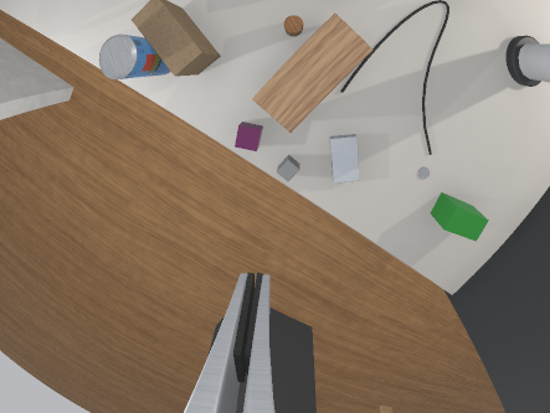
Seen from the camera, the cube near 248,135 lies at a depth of 40 cm.
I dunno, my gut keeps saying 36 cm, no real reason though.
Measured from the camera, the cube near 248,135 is 40 cm away.
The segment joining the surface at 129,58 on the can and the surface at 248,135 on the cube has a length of 19 cm.
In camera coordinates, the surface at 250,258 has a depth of 139 cm.
